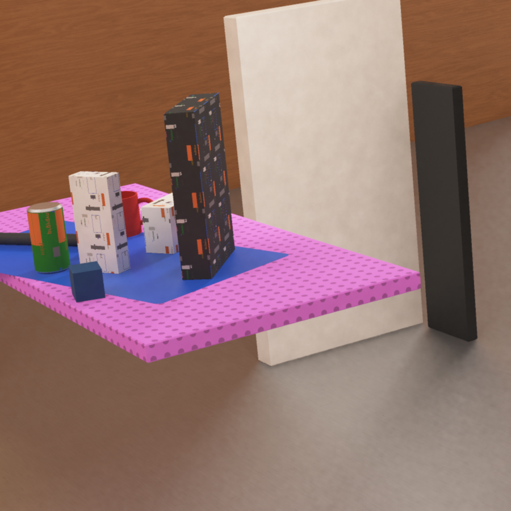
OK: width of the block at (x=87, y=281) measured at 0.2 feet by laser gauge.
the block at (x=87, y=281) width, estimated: 0.2 feet
